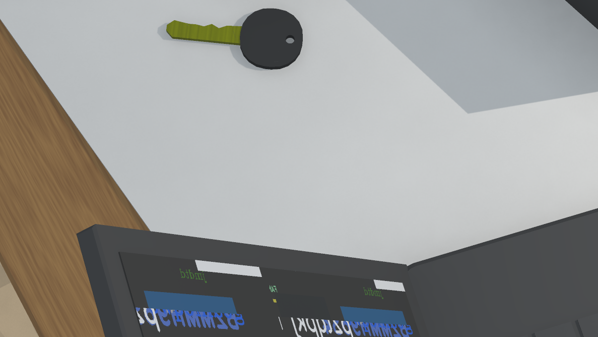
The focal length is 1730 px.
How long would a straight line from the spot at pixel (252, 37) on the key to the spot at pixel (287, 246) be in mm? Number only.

96

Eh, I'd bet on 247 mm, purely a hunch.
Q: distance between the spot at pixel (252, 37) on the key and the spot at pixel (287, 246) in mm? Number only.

96

